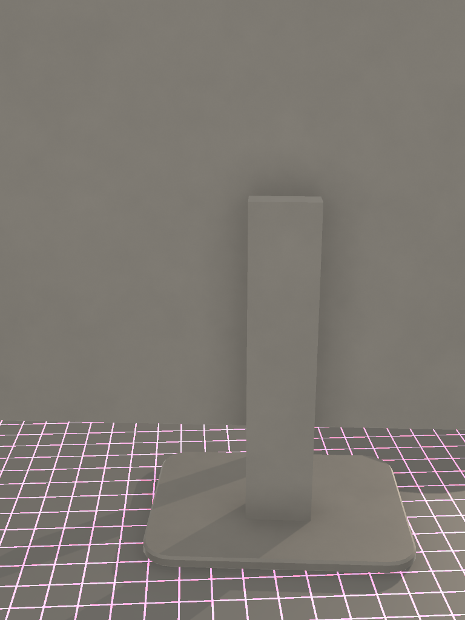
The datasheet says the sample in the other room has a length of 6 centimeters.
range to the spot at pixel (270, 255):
57.5 centimeters
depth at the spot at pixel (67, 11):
55.1 centimeters
